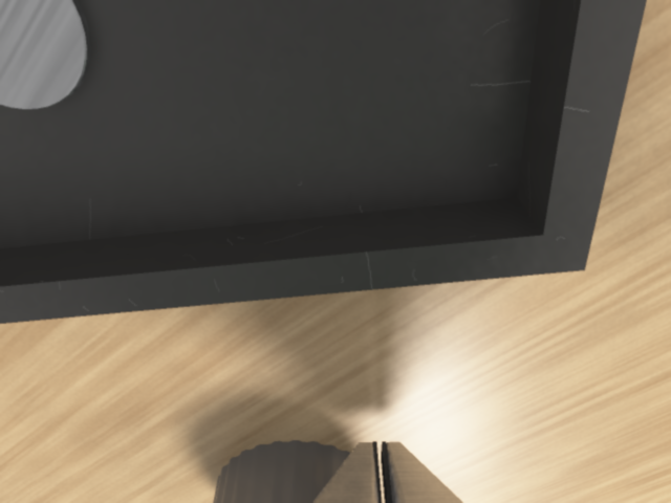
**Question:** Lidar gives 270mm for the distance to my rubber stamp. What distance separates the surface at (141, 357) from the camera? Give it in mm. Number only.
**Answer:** 108

